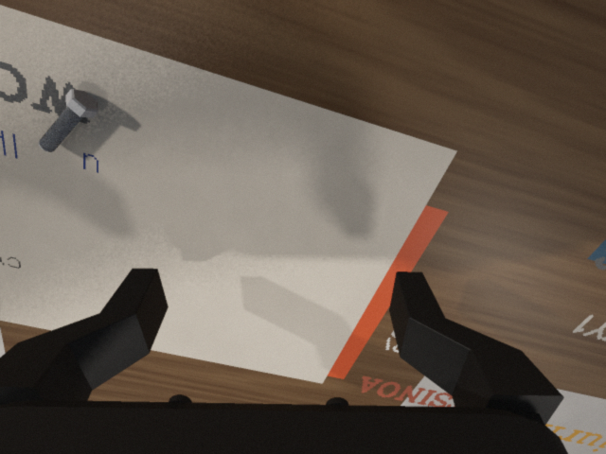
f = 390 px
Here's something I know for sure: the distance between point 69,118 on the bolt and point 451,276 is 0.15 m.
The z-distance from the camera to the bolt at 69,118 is 0.12 m.
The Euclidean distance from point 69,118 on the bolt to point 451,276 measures 0.15 m.
